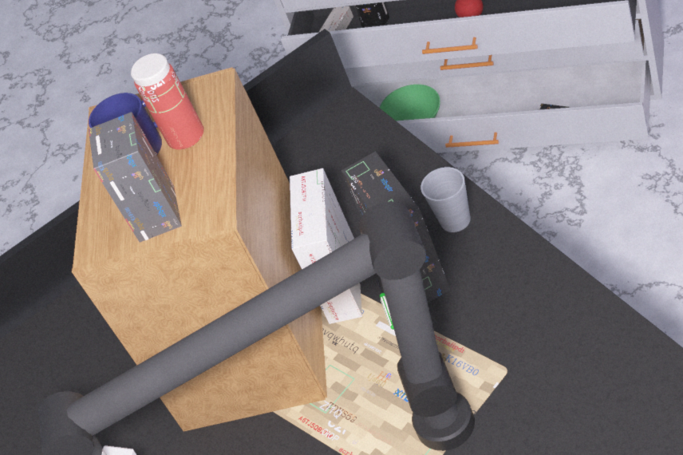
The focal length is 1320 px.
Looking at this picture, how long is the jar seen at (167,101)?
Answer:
0.16 m
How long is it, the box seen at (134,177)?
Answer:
0.18 m
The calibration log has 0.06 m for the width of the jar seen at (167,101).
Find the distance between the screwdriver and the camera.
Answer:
2.24 m
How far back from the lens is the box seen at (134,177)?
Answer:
1.82 m
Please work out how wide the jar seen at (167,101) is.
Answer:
0.06 m
